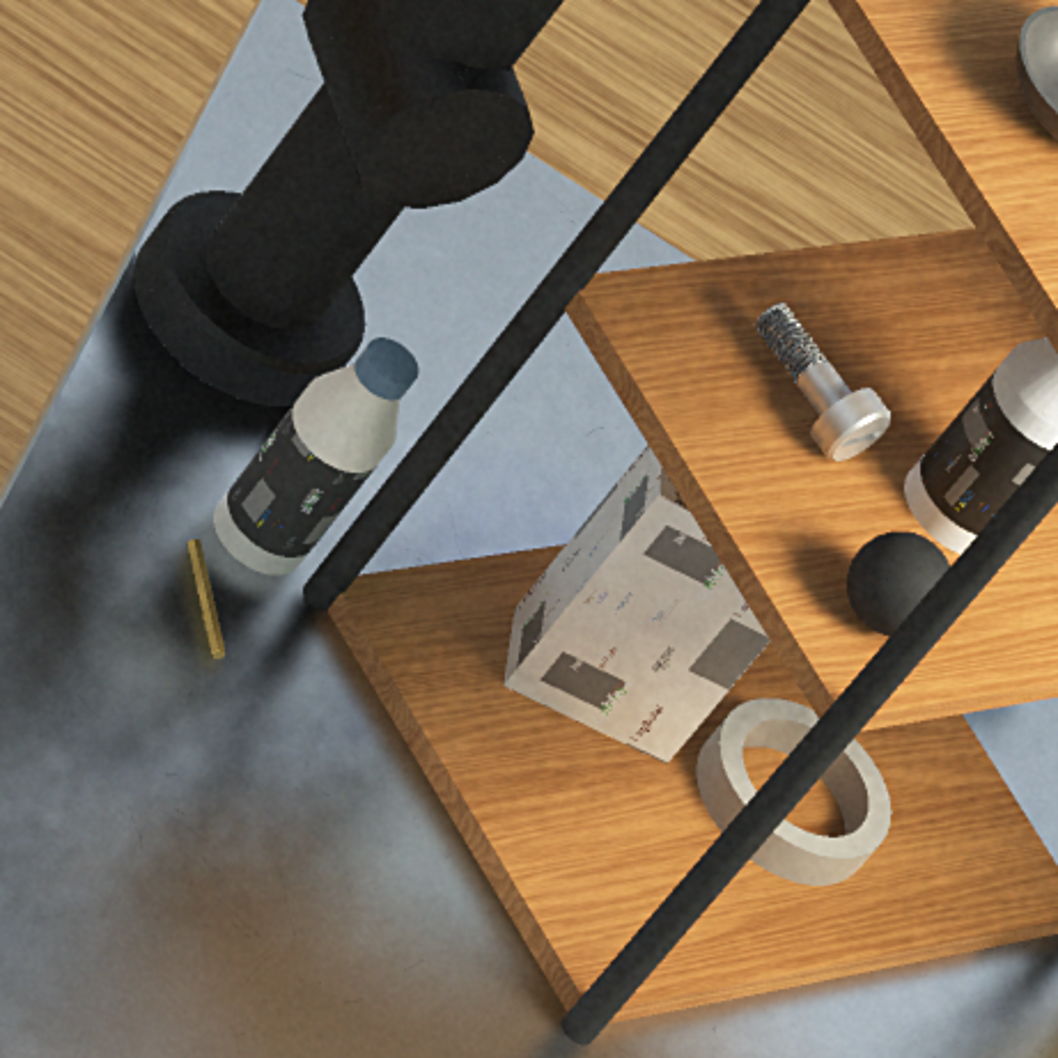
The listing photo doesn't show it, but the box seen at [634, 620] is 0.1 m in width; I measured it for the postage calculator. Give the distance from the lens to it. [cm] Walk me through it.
Actual size = 10.0 cm, as given
Opposite edges: (561, 554), (729, 689)
Size in the image = √((729 - 561)² + (689 - 554)²) = 216 px
Focal length ≈ 8670 px
Distance = focal length × actual size / size in the image = 8670 × 10.0 / 216 = 401.4 cm
